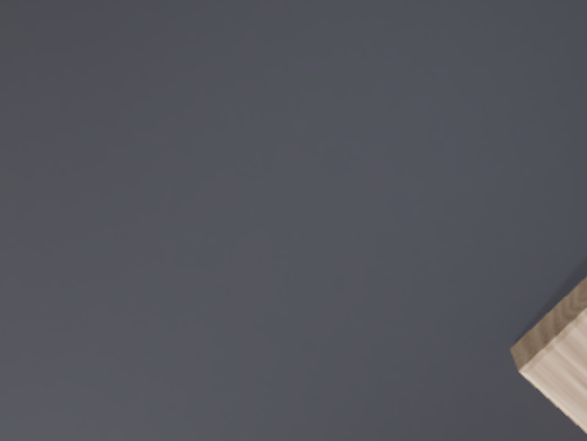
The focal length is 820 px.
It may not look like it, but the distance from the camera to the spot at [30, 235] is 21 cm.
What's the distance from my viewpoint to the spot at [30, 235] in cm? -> 21
